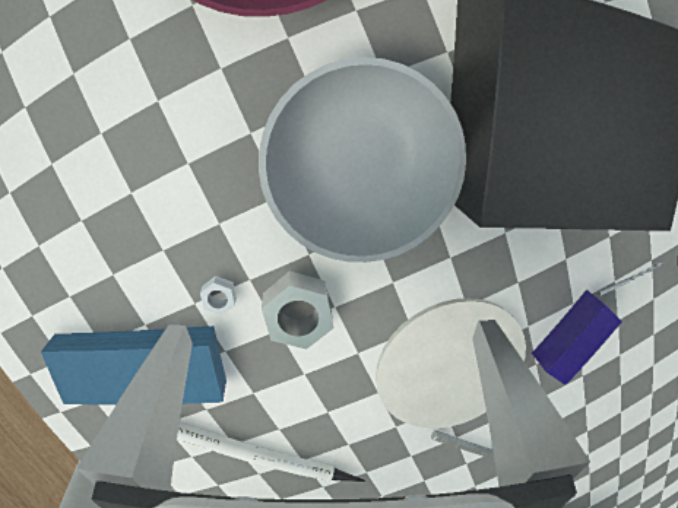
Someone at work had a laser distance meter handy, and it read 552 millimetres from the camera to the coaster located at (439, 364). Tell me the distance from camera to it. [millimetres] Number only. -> 552
